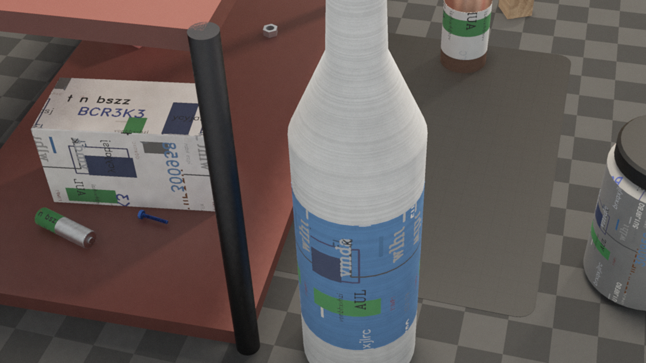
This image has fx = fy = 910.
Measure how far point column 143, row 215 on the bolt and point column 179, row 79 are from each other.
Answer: approximately 18.1 cm
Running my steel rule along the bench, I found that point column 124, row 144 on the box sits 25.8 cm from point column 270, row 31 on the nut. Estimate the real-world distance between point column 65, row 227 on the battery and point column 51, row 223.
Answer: approximately 1.4 cm
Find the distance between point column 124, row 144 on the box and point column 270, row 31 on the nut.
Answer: 25.8 cm
